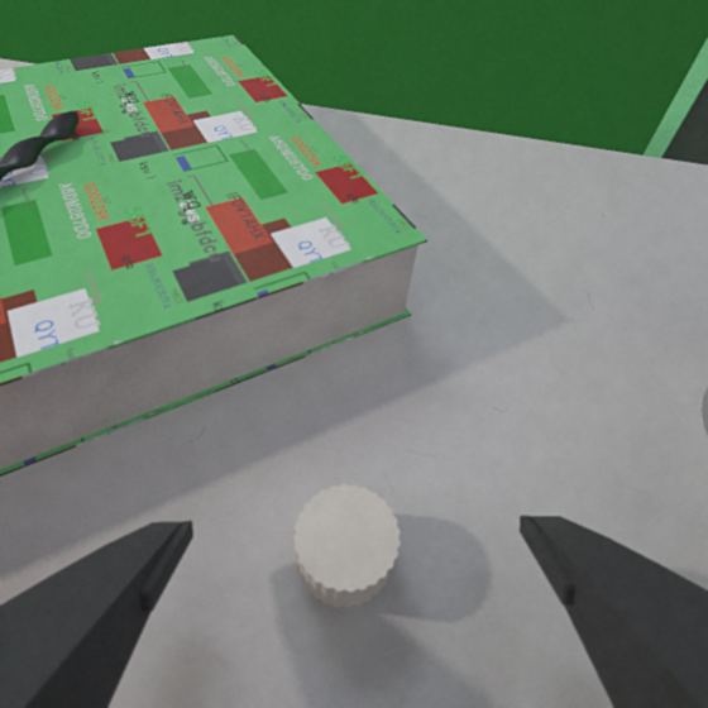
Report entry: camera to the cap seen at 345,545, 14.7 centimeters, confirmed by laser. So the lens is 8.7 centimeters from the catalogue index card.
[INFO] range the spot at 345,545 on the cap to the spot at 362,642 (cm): 3
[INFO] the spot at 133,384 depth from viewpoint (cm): 17.6
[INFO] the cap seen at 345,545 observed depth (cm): 14.7
